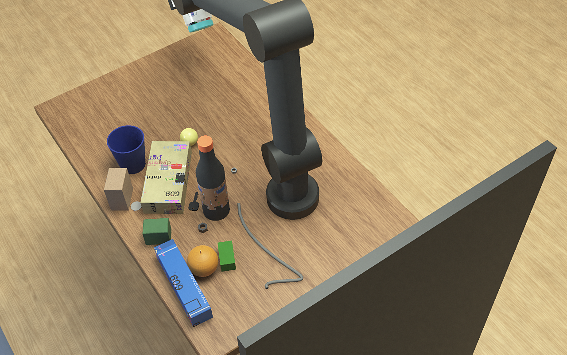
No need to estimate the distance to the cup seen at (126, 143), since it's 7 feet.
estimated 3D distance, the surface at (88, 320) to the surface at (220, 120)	3 feet
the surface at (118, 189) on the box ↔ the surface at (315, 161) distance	2 feet
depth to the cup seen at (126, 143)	7 feet
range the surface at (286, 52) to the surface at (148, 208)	2 feet
